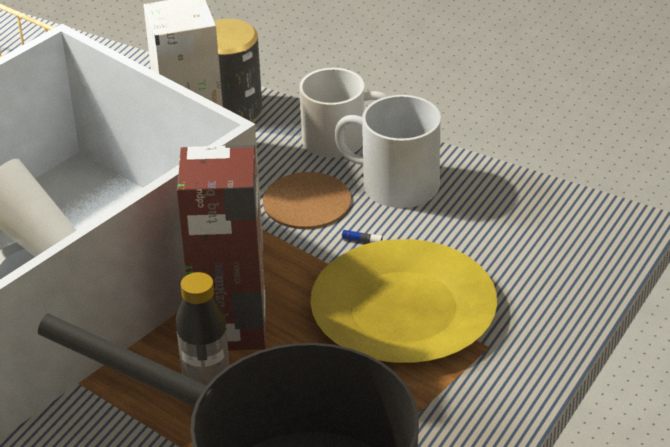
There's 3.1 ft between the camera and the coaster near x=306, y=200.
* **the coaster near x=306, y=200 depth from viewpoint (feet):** 3.1
